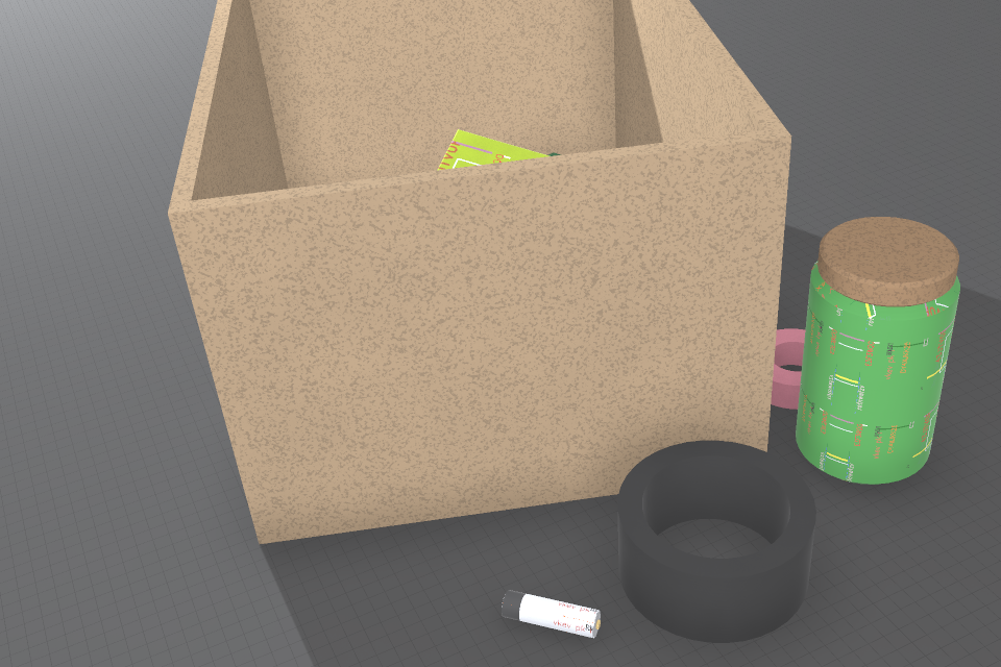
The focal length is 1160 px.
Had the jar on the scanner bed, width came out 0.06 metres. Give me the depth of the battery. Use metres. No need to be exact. 0.48 metres
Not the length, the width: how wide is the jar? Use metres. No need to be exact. 0.06 metres
